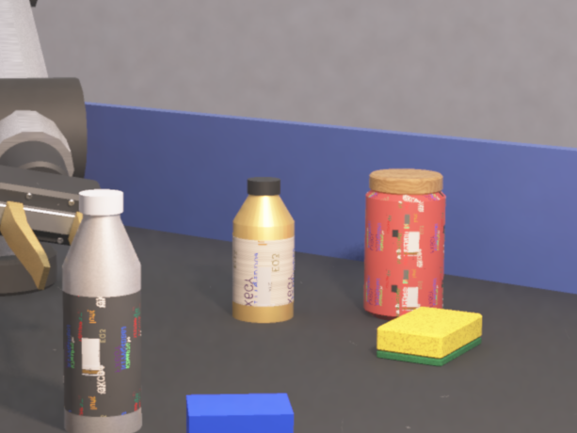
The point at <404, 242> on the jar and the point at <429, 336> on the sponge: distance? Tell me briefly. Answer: Just about 16 cm.
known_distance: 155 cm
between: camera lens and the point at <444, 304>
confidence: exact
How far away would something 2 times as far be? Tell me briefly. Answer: It works out to 310 cm.
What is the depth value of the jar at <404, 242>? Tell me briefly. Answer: 146 cm from the camera.
